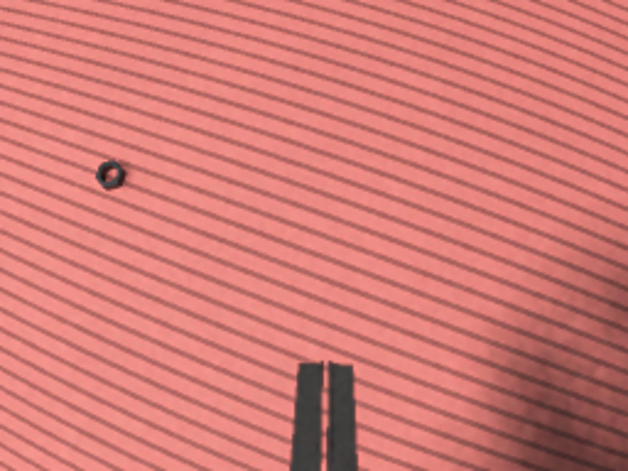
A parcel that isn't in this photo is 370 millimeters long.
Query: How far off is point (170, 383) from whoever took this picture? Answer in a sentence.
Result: Seen from the camera, point (170, 383) lies at a depth of 275 millimeters.
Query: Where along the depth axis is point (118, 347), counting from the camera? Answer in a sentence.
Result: The distance between the lens and point (118, 347) is 281 millimeters.
